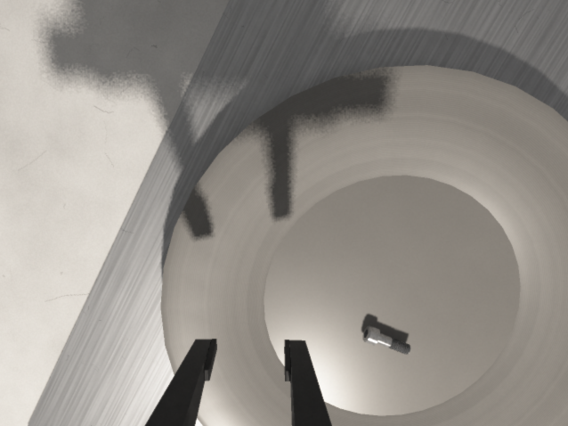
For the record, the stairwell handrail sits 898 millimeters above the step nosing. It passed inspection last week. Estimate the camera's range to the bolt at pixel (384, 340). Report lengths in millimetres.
The bolt at pixel (384, 340) has a depth from the camera of 230 millimeters.
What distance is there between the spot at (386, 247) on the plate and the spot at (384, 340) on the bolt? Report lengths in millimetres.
The Euclidean distance from the spot at (386, 247) on the plate to the spot at (384, 340) on the bolt measures 51 millimeters.
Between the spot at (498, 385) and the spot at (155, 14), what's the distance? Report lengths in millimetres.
Straight-line distance, the spot at (498, 385) to the spot at (155, 14): 267 millimeters.
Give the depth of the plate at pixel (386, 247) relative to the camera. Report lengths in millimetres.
The distance between the lens and the plate at pixel (386, 247) is 227 millimeters.
